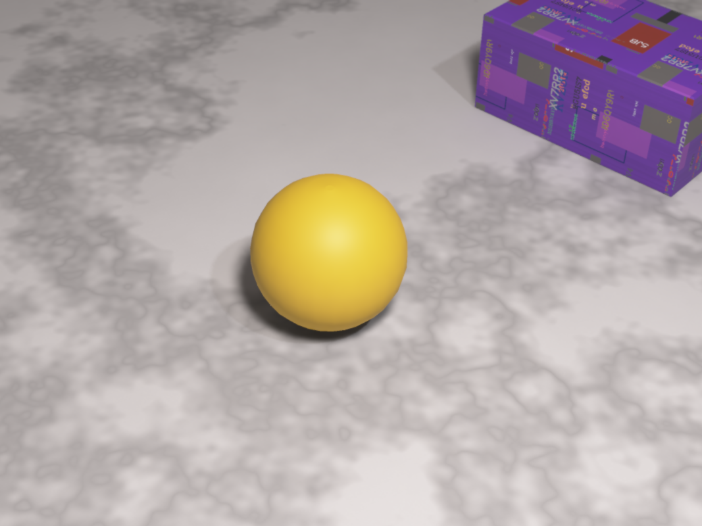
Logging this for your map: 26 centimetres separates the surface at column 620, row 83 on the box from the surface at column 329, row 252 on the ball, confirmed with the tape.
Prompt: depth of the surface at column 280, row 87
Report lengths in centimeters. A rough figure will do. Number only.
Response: 86

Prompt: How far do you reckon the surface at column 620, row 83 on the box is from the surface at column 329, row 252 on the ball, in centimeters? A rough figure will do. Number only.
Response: 26

